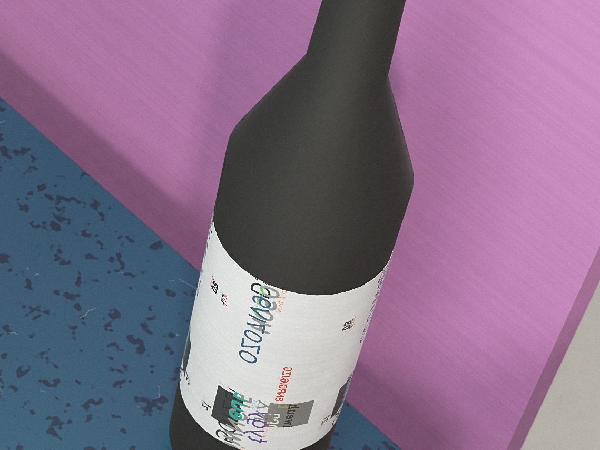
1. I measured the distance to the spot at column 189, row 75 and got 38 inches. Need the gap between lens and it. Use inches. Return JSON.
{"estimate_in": 38}
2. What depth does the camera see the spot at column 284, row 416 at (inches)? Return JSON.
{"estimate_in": 30.5}
